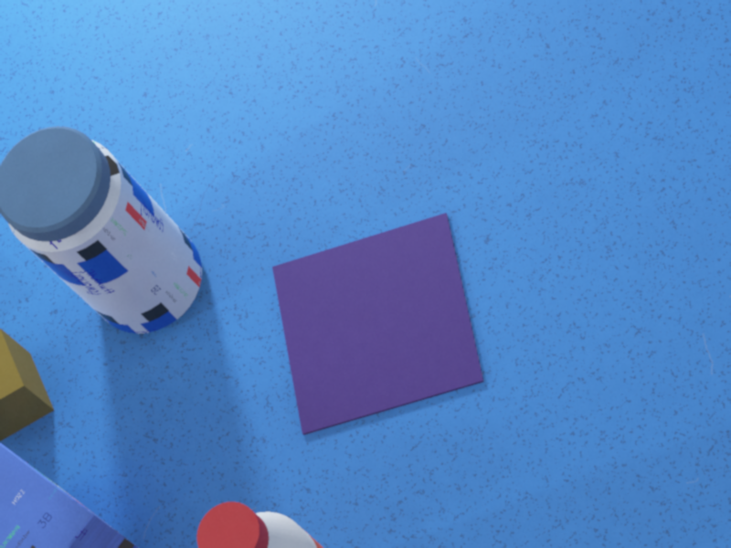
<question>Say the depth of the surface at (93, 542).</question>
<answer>1.21 m</answer>
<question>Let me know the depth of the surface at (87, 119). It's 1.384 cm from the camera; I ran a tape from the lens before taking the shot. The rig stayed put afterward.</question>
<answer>Roughly 1.384 m. The 1.384 cm figure must have the wrong number or unit.</answer>
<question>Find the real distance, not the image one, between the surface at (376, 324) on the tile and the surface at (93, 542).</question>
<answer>0.189 m</answer>
